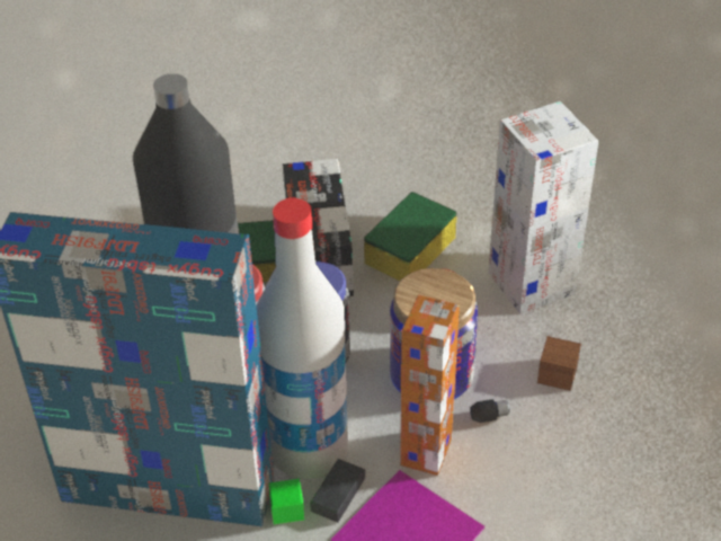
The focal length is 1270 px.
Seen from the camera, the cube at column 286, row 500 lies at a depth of 1129 millimeters.
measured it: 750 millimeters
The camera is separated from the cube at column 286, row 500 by 750 millimeters.
